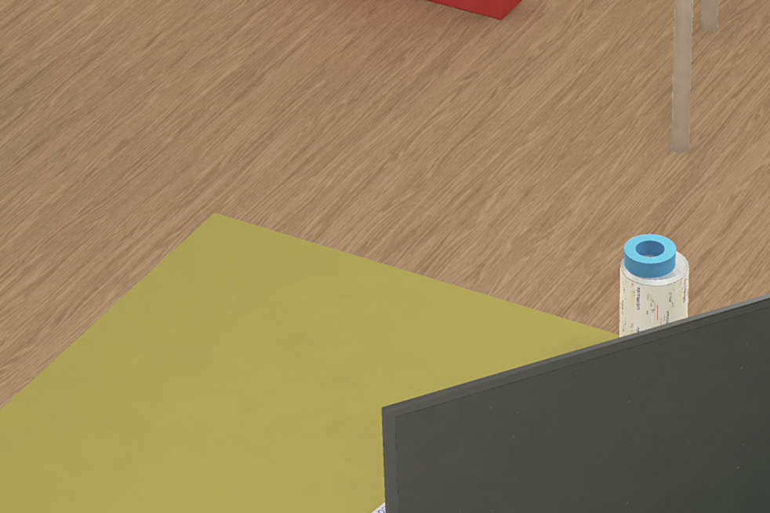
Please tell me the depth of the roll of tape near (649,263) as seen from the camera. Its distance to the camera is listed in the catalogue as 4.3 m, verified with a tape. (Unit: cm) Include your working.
Depth = 430.0 cm (given)
So the depth is 430.0 cm.
